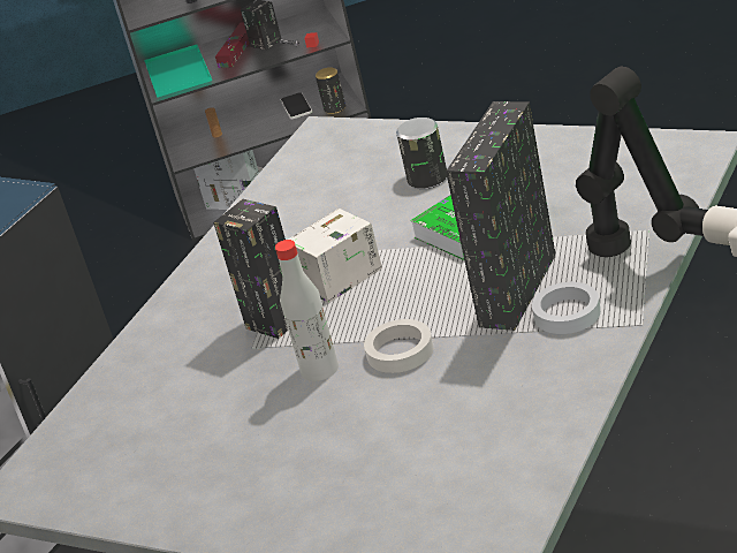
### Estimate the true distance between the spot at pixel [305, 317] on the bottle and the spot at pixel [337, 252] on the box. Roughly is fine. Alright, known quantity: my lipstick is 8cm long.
24cm

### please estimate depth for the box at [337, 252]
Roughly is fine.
261cm

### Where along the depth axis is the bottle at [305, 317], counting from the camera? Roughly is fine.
240cm

